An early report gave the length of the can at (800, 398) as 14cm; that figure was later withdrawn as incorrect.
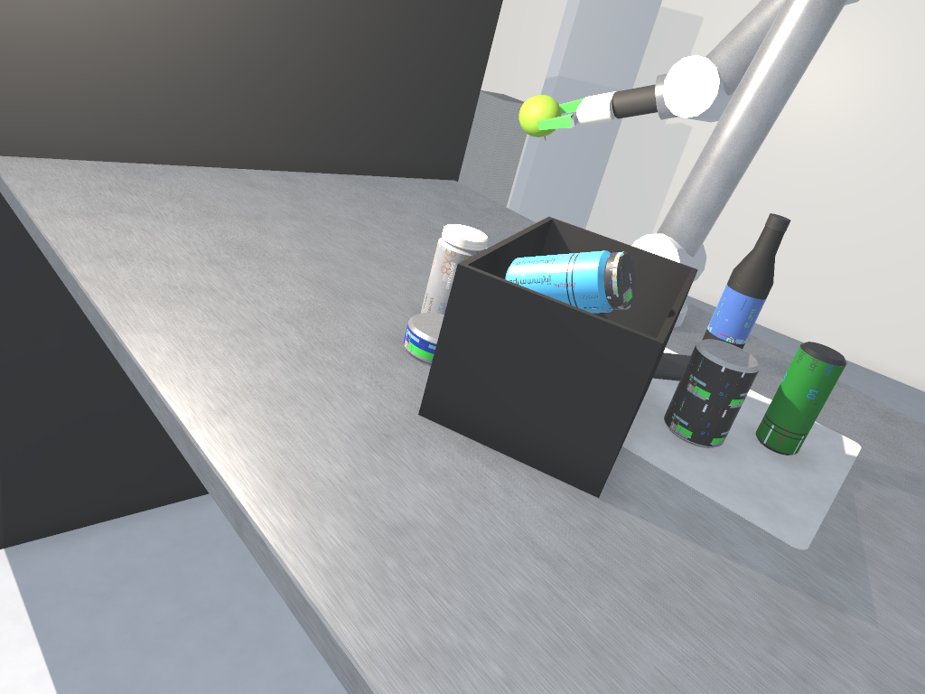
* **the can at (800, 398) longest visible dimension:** 13.9cm
